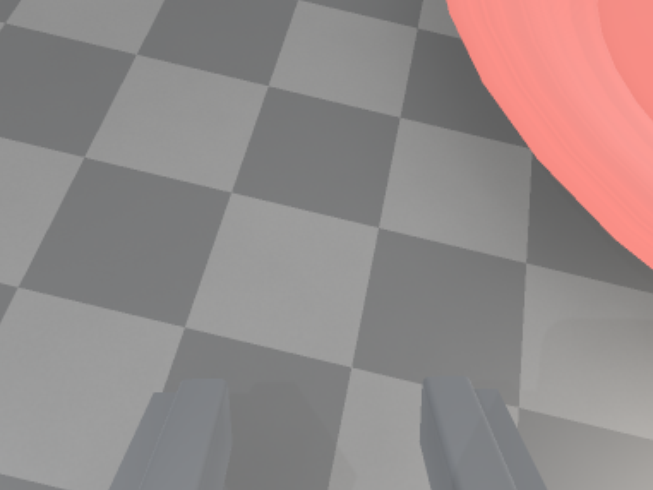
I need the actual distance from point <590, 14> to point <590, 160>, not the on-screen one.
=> 7 cm
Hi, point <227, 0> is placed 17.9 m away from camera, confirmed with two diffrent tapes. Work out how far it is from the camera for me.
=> It looks closer to 17.9 cm, so I'd double-check that 17.9 m.
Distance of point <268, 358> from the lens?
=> 12.7 cm
